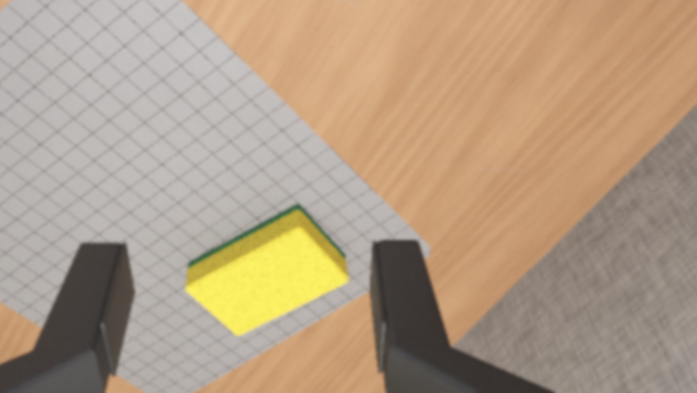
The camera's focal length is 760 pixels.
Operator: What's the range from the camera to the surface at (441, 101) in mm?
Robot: Close to 517 millimetres.
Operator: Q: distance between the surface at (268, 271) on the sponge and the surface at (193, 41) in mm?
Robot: That's roughly 184 millimetres.
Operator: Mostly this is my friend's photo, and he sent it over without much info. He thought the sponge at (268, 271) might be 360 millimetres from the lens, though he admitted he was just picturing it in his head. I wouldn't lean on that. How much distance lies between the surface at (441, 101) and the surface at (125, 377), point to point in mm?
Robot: It's about 374 millimetres.
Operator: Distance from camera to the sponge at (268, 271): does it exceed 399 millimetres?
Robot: yes
